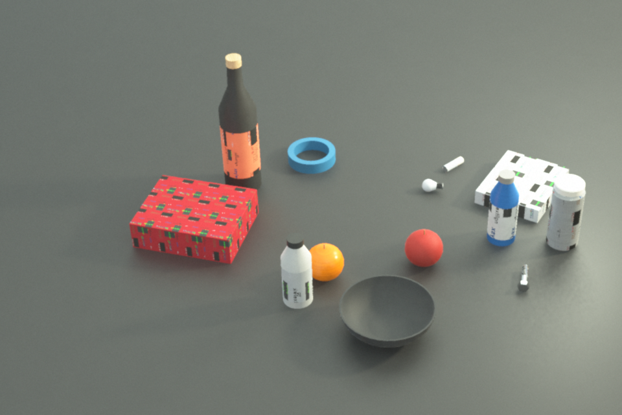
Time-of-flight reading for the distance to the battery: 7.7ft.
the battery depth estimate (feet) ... 7.7
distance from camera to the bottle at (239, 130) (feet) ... 7.3
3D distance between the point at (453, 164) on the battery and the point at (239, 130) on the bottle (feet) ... 1.5
